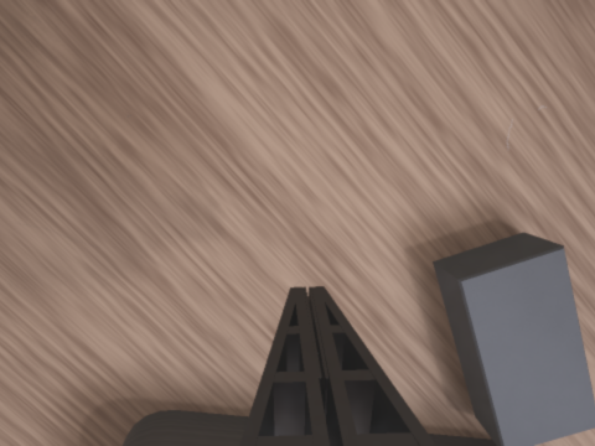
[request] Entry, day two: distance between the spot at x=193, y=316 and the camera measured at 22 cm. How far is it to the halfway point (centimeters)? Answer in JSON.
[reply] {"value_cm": 11}
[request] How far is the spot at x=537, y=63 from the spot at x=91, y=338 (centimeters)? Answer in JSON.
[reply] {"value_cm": 28.6}
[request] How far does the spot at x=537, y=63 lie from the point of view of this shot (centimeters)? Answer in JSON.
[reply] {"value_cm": 20.8}
